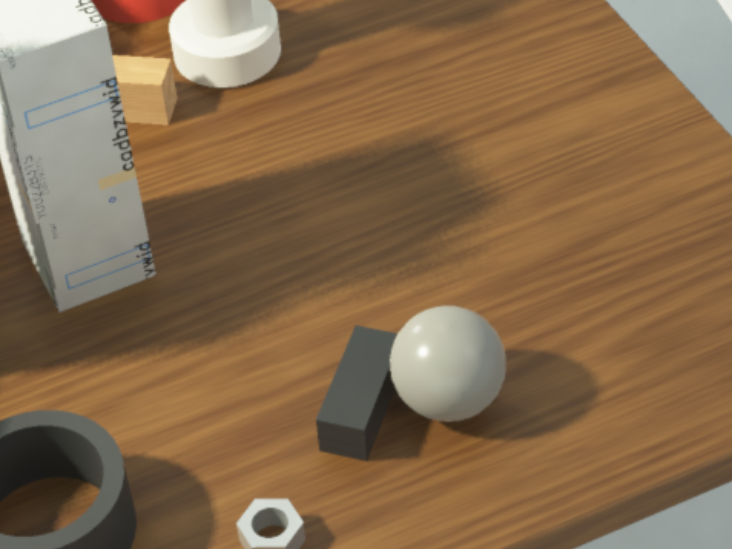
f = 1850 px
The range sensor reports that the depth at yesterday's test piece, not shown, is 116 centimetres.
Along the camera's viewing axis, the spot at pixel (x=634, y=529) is 200.5 centimetres out.
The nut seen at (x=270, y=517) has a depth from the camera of 103.2 centimetres.
